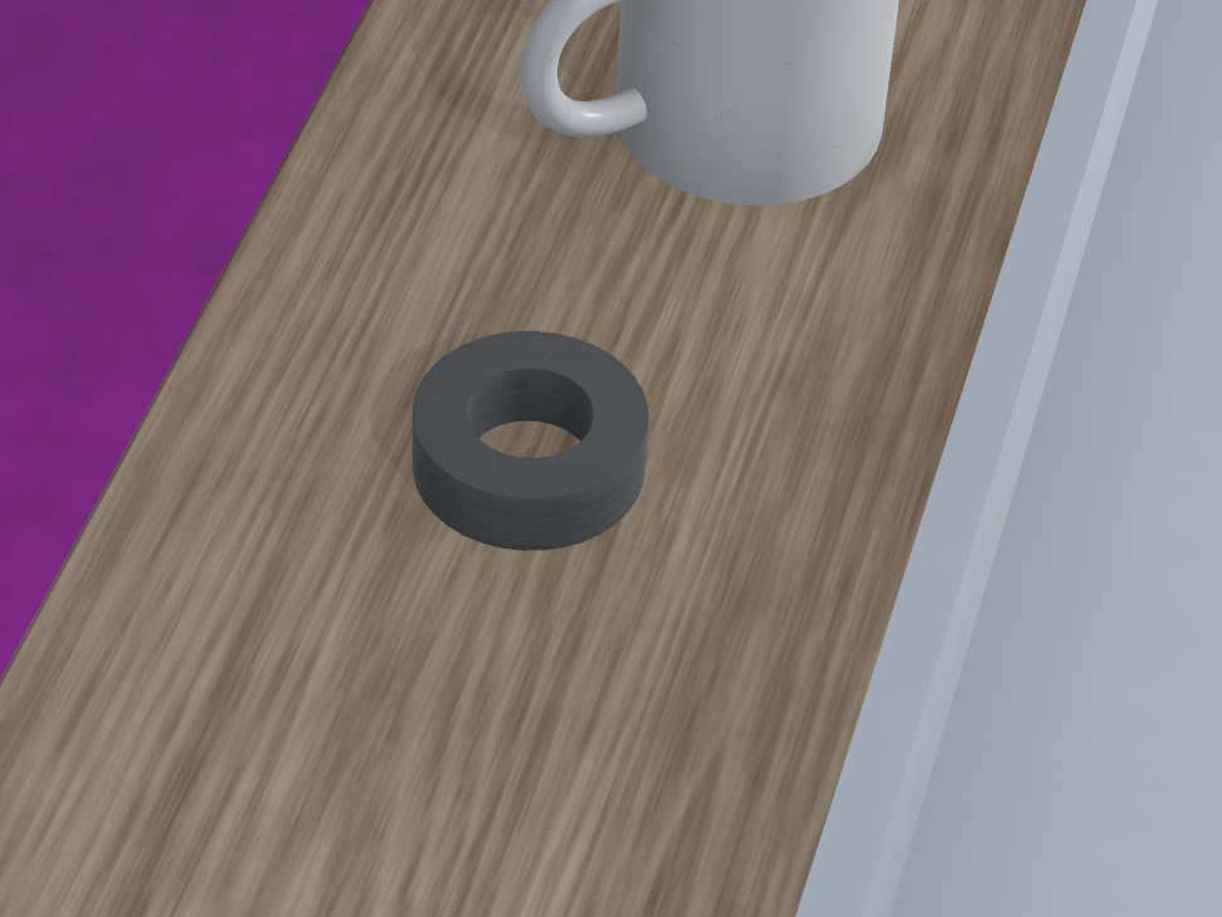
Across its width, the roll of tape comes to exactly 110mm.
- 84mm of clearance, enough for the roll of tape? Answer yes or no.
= No
